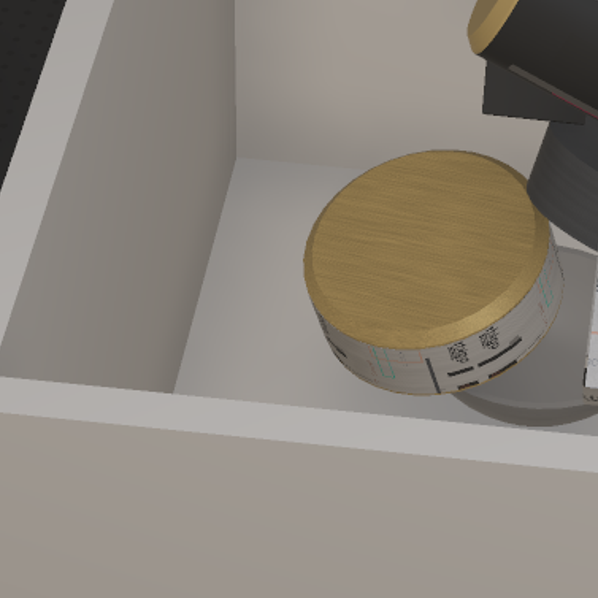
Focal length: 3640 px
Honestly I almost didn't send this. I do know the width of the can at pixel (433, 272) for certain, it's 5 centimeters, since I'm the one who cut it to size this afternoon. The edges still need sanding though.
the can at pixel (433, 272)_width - 5 centimeters.
